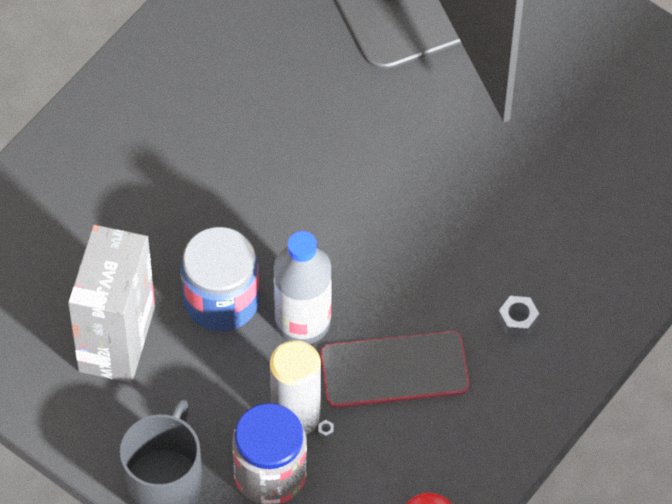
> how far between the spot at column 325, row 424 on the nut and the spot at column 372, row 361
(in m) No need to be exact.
Just about 0.1 metres.
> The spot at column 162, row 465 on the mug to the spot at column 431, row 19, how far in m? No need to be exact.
0.6 metres or so.
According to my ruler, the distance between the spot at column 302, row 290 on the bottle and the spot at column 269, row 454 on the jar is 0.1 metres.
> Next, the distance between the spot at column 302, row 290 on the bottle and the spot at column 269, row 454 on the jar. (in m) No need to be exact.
It comes to 0.1 metres.
